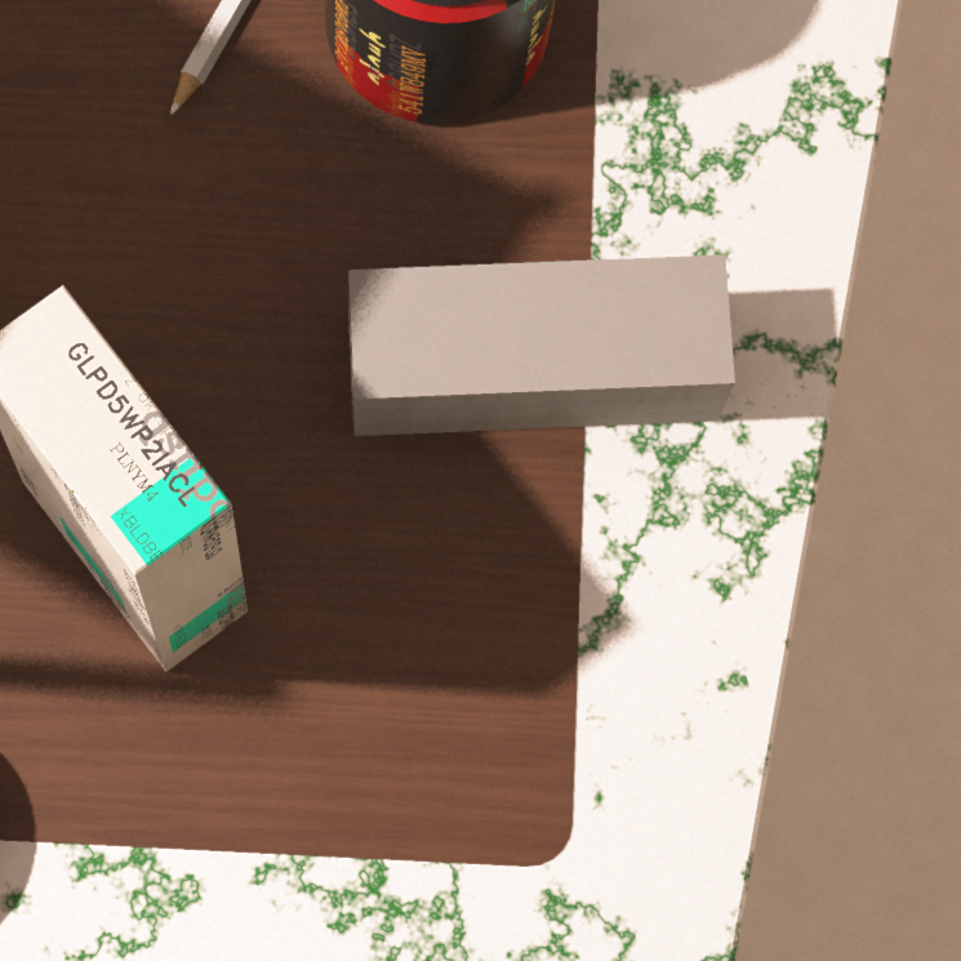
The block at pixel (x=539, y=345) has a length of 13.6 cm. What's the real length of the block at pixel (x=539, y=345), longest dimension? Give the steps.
True size ≈ 13.6 cm (as stated)
No estimate is needed, so the answer is 13.6 cm.
